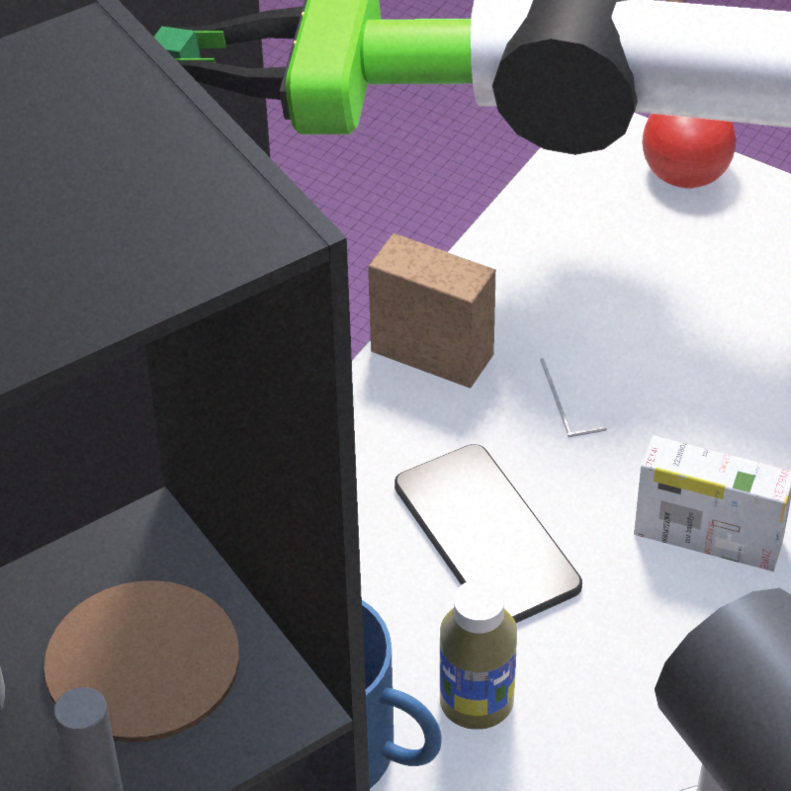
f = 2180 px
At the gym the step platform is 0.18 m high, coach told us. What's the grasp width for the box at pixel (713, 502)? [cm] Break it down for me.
Distance from the camera ≈ 141.0 cm
Opposite edges: (639, 484), (786, 522)
Apparent span = sqrt((786 - 639)^2 + (522 - 484)^2) = 152 px
Physical span = distance from the camera * apparent span / focal length = 141.0 * 152 / 2180 = 9.8 cm
